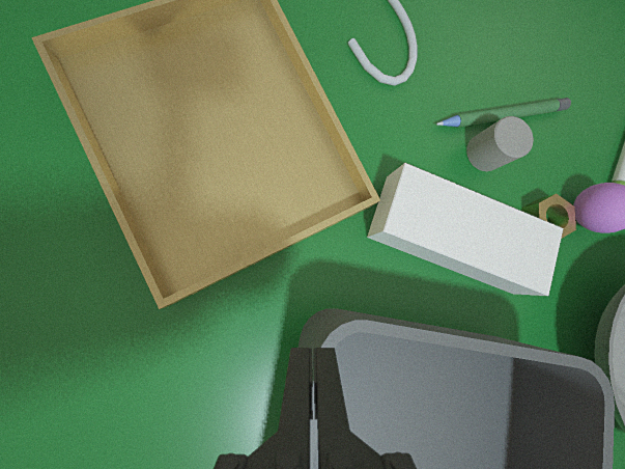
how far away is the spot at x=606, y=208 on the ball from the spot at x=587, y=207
around 12 mm
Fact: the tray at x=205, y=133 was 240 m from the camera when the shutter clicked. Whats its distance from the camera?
I think there's been a mix-up: it looks like 237 mm, not 240 m.
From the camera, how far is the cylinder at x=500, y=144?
around 240 mm
